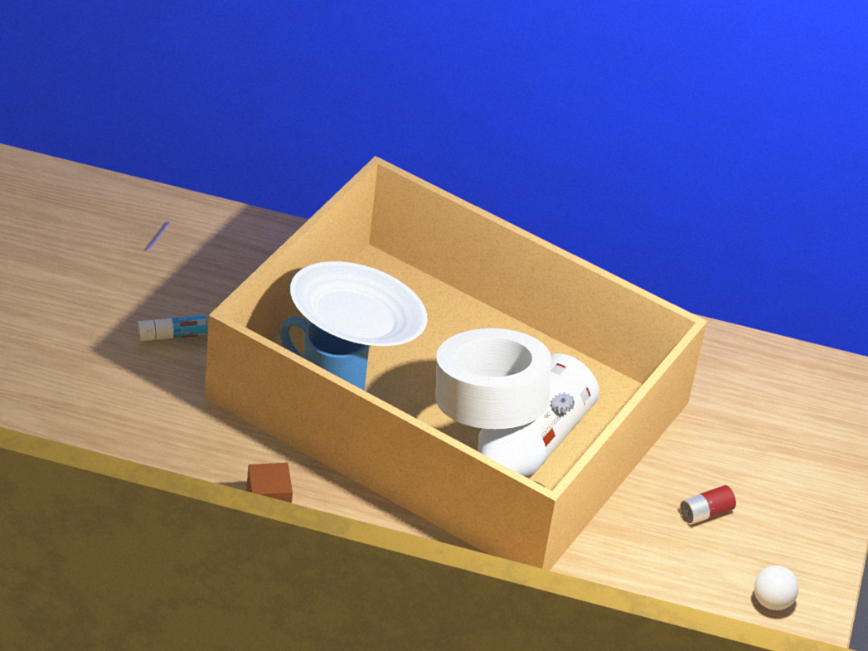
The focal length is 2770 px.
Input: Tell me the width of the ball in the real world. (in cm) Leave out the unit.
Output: 4
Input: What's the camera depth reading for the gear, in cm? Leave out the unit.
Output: 275
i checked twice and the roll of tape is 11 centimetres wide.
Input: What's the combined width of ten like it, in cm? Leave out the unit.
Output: 110
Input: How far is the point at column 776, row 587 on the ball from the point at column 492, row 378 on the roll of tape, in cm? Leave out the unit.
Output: 33
